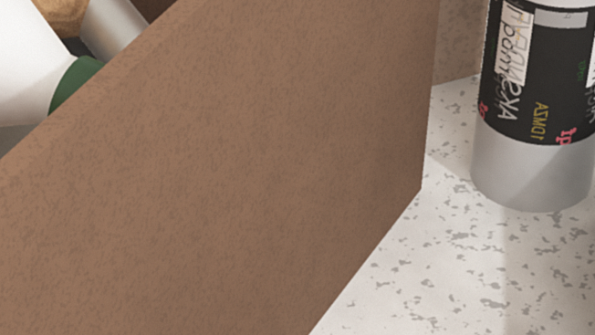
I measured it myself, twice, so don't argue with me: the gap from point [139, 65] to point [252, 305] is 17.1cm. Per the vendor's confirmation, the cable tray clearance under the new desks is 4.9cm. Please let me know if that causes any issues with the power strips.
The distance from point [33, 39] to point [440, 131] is 33.2cm.
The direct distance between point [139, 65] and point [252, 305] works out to 17.1cm.
